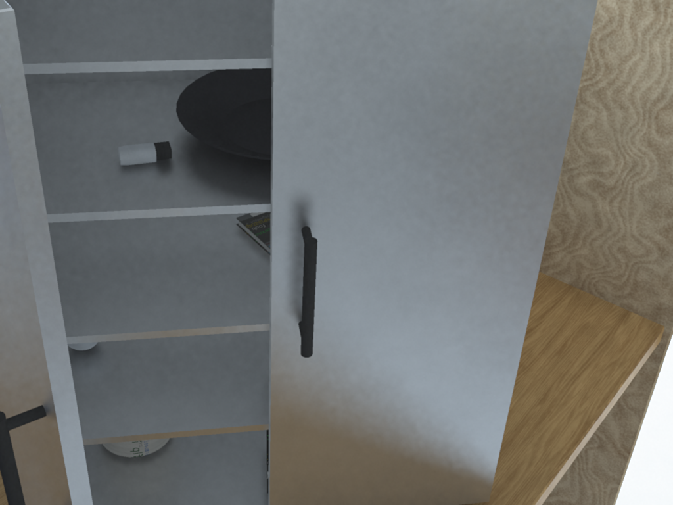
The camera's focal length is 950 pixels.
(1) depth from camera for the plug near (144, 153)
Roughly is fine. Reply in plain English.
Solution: The plug near (144, 153) sits 33 inches from the camera.
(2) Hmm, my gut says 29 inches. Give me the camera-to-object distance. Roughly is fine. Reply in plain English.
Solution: The camera depth at the plug near (144, 153) is 33 inches.
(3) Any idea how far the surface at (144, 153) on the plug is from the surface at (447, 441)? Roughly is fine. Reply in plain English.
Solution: Going straight from the surface at (144, 153) on the plug to the surface at (447, 441) covers 17 inches.
